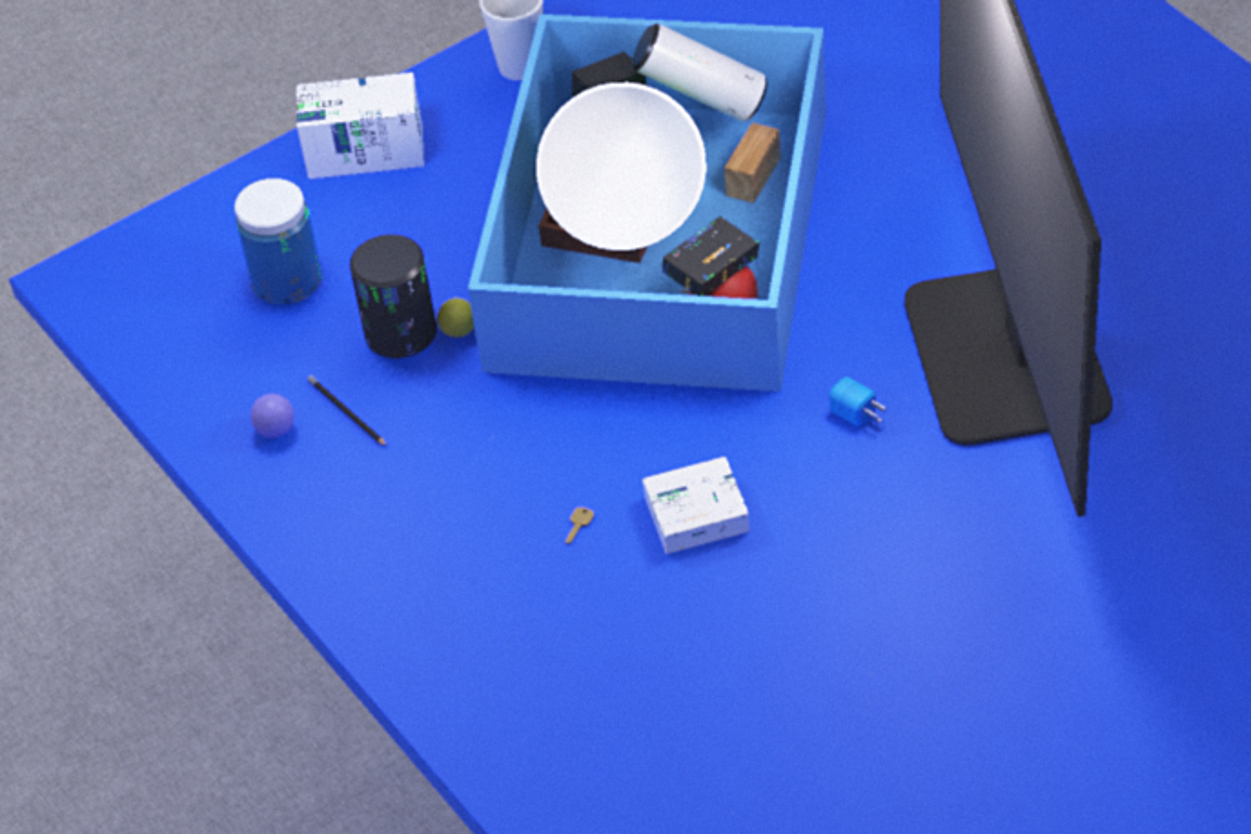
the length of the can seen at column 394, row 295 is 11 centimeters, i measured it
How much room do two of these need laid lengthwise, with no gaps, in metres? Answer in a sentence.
It works out to 0.22 m.

